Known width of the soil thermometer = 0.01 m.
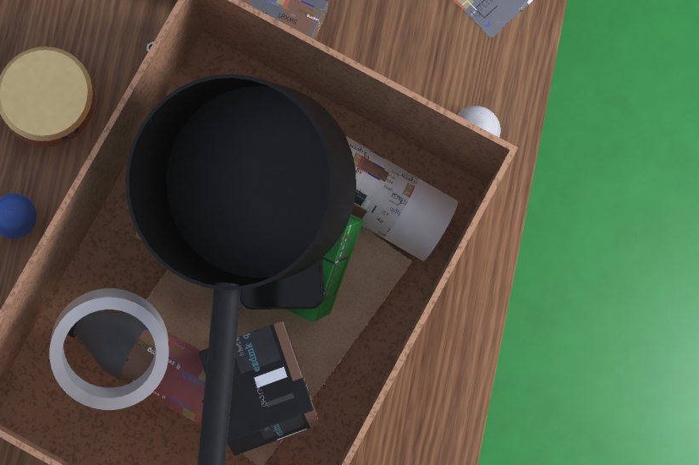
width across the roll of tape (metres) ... 0.1
